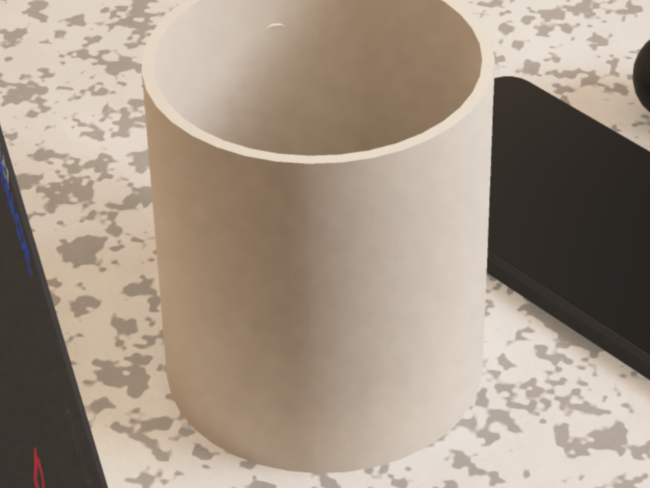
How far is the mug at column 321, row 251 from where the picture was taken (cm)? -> roughly 53.2 cm
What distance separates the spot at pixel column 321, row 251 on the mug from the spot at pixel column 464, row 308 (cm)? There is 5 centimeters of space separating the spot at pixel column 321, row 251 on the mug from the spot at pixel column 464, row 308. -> 5 cm
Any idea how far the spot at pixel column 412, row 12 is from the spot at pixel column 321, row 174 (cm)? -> roughly 7.3 cm
